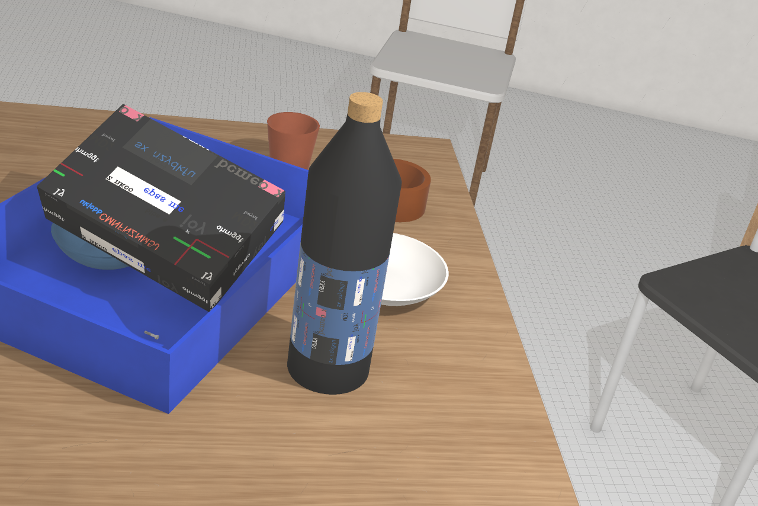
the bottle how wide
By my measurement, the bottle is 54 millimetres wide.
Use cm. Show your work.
Physical span ~ 5.4 cm (given)
So the width is 5.4 cm.
